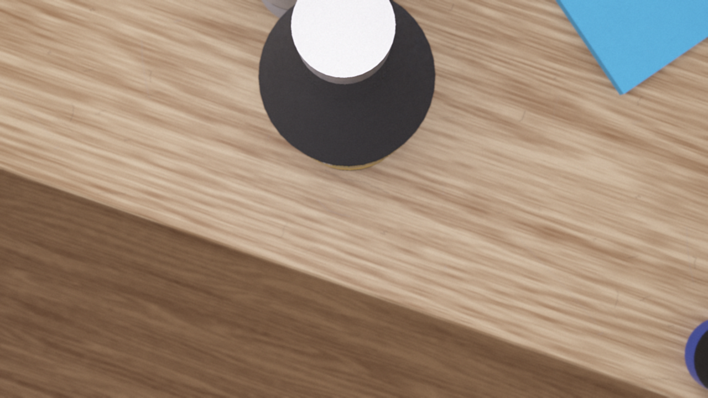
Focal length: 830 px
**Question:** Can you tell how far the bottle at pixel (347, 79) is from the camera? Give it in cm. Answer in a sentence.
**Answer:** Seen from the camera, the bottle at pixel (347, 79) lies at a depth of 24.6 centimeters.

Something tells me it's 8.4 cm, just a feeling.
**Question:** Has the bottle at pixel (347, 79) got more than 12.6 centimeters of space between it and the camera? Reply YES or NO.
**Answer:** YES

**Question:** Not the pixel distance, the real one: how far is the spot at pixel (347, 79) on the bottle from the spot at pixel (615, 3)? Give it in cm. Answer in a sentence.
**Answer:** The vector from the spot at pixel (347, 79) on the bottle to the spot at pixel (615, 3) has a length of 34.3 centimeters.

